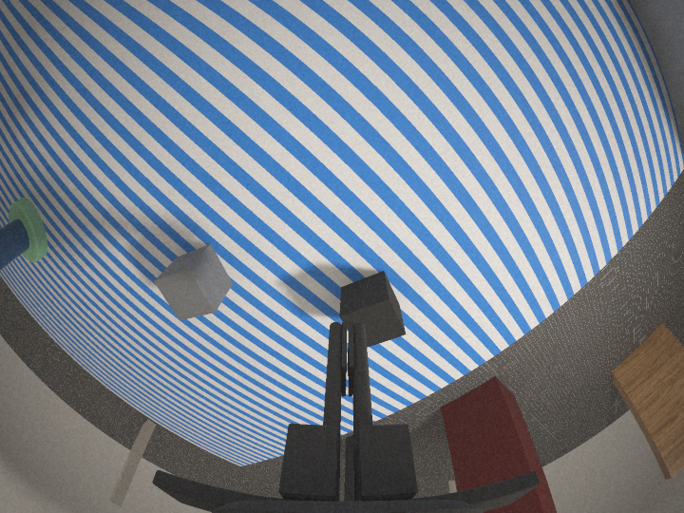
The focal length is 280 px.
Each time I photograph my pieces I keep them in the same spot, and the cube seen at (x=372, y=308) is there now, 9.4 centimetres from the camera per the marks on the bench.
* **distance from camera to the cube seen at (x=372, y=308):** 9.4 centimetres
